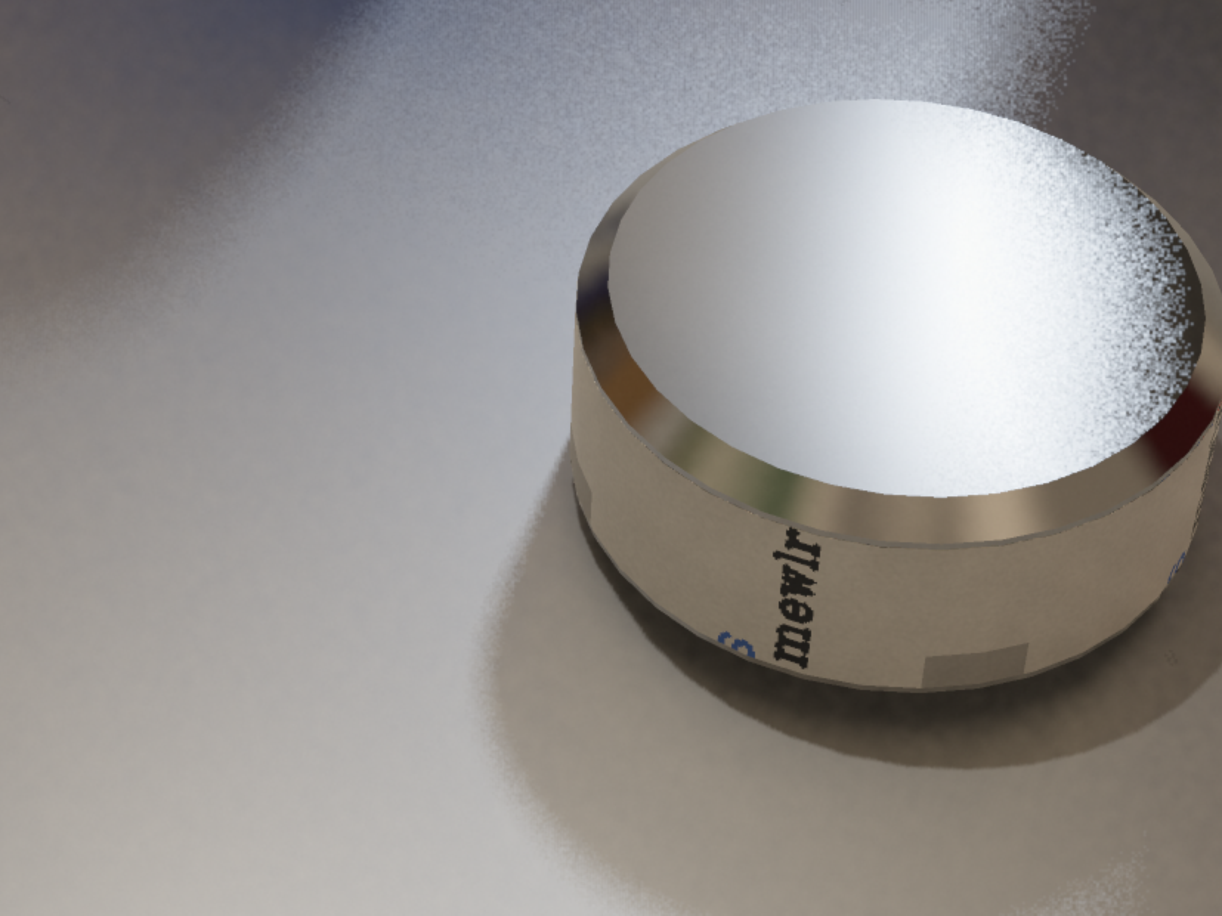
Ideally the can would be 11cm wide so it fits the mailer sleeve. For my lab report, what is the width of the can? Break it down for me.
Depth ≈ 43.3 cm
Edges: (573, 378), (1221, 413)
Size in pixels = √((1221 − 573)² + (413 − 378)²) = 649 px
Focal length ≈ 3400 px
Physical size = depth × size in pixels / focal length = 43.3 × 649 / 3400 = 8.3 cm
